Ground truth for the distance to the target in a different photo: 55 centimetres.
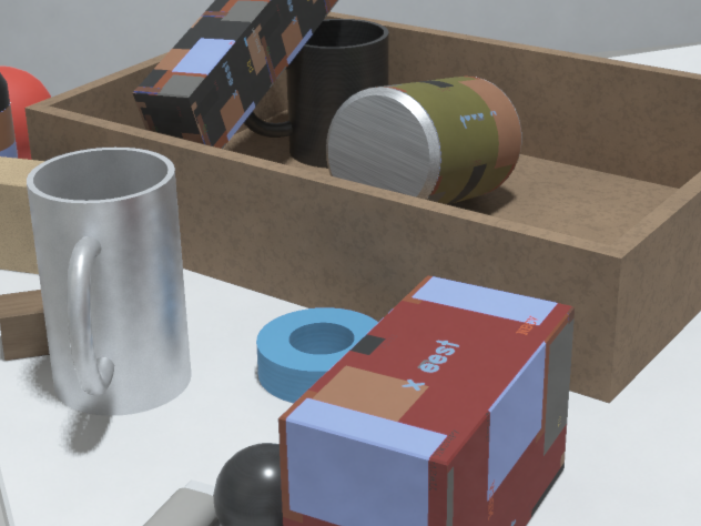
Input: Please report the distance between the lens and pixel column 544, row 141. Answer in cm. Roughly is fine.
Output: 90 centimetres
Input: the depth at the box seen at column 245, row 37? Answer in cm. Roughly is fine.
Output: 80 centimetres
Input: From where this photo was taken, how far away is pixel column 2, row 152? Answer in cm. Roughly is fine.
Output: 81 centimetres
